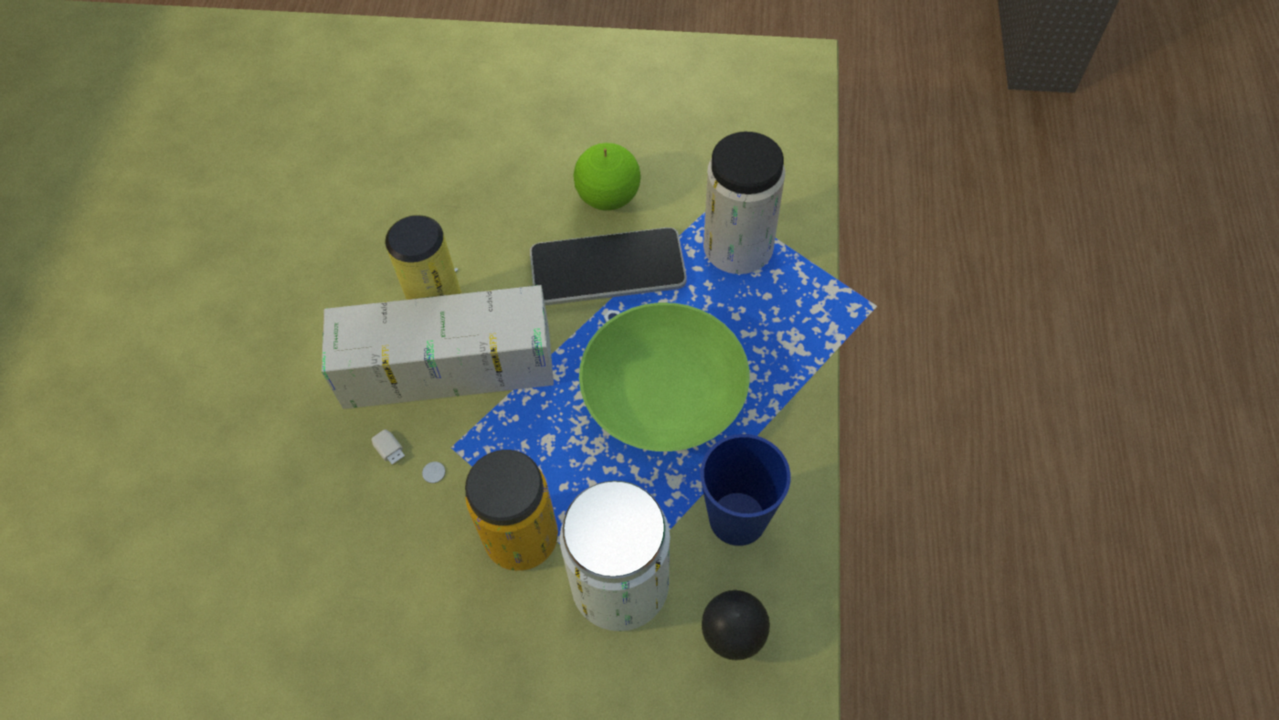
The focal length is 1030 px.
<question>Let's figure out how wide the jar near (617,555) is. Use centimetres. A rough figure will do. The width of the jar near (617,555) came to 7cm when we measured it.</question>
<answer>7cm</answer>
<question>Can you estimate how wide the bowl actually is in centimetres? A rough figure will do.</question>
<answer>14cm</answer>
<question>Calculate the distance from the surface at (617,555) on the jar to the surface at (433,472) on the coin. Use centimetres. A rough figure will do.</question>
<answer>22cm</answer>
